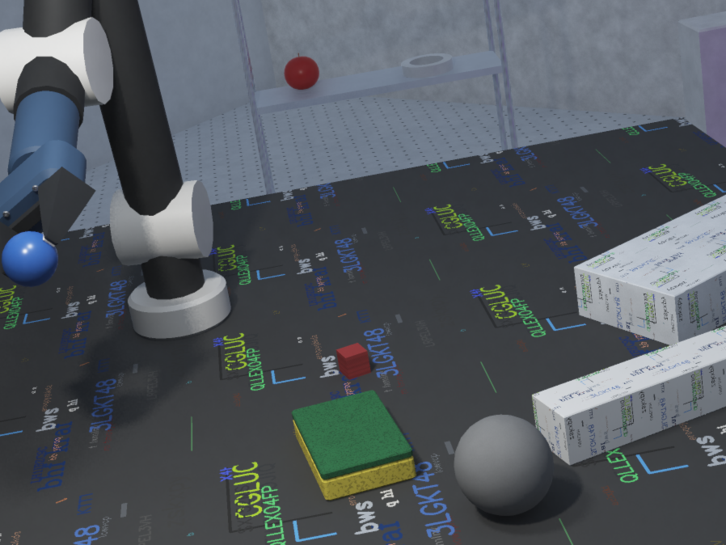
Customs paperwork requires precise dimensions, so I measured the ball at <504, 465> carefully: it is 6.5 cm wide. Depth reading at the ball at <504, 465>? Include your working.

Actual size ≈ 6.5 cm (as stated)
Opposite edges: (454, 465), (553, 465)
Apparent size = 553 − 454 = 99 px
Focal length ≈ 1340 px
Distance from the camera = focal length × actual size ÷ apparent size = 1340 × 6.5 ÷ 99 = 88.0 cm
